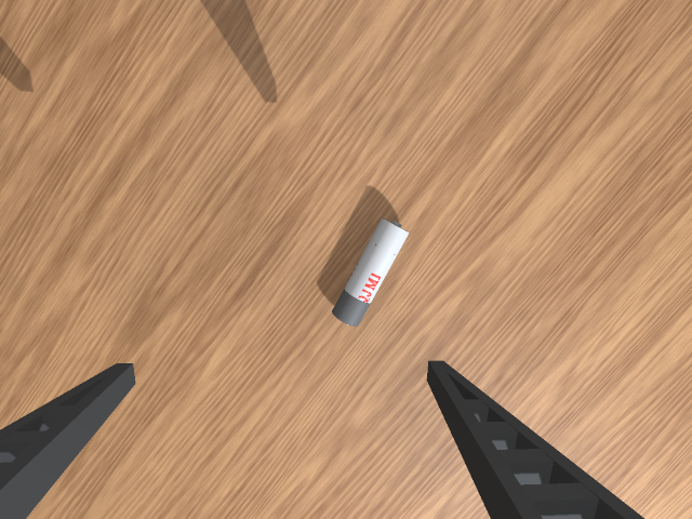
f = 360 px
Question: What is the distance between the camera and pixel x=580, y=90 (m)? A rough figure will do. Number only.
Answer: 0.16

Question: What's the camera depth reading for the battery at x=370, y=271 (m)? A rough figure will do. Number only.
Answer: 0.16

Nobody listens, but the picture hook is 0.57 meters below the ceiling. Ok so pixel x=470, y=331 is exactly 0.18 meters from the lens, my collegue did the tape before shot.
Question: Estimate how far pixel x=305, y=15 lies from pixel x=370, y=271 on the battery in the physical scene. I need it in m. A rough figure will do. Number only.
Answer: 0.11

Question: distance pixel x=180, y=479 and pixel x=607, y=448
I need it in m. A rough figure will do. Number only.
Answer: 0.23

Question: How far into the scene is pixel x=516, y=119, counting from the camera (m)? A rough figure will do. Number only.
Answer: 0.16

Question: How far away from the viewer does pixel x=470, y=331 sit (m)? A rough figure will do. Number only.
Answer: 0.18

